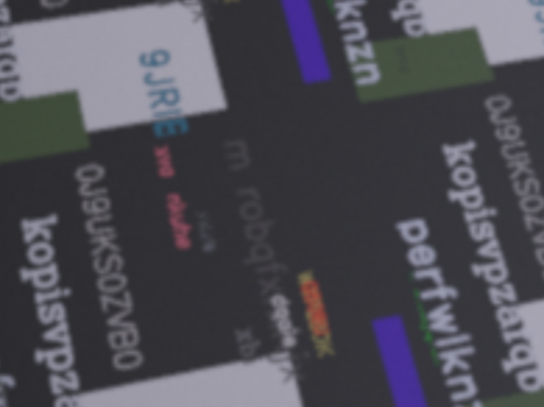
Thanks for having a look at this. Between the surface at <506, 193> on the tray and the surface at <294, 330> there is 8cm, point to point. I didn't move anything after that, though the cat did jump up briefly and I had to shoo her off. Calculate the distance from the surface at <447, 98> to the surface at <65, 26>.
12.2cm.
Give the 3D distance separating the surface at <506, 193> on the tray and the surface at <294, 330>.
8cm.
